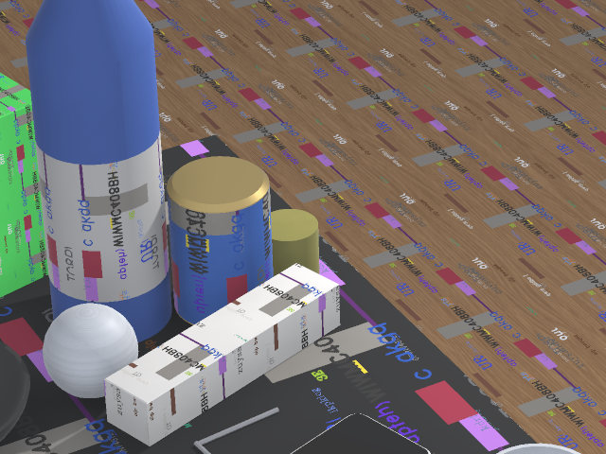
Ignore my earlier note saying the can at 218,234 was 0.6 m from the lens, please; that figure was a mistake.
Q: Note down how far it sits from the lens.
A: 1.7 m
